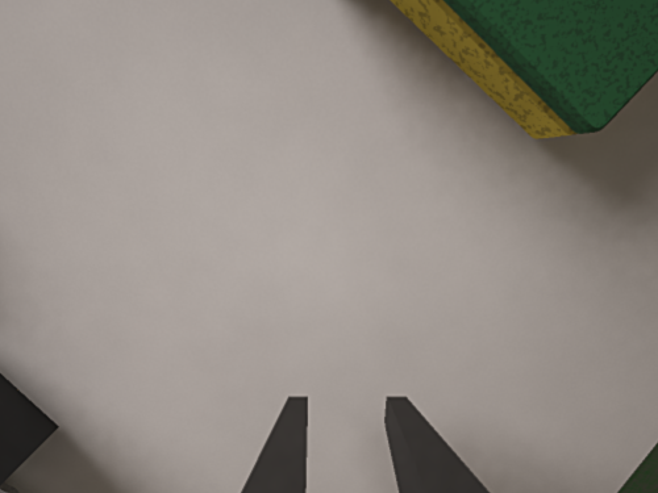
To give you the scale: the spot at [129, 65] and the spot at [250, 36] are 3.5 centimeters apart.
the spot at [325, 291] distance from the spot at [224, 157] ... 5.3 centimeters
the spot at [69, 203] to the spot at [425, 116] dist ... 11.2 centimeters
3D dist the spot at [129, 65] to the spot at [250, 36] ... 3.5 centimeters
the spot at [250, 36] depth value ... 10.5 centimeters
